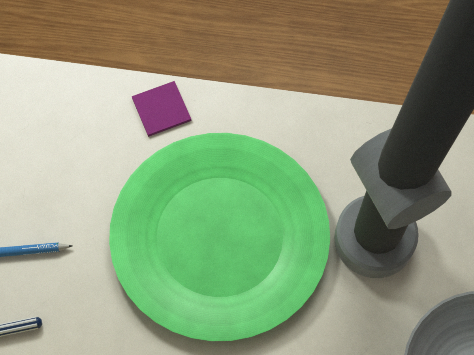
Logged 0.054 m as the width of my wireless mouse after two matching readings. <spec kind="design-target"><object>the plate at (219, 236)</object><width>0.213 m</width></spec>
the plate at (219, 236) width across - 0.262 m
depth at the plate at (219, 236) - 1.188 m
